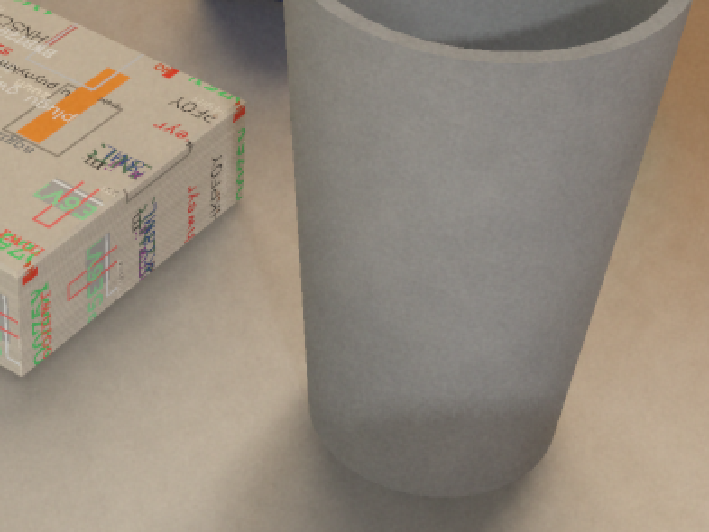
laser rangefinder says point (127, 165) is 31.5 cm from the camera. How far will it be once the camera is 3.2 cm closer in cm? 28.3 cm
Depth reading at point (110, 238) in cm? approx. 31.2 cm
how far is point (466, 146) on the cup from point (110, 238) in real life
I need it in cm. approx. 8.1 cm
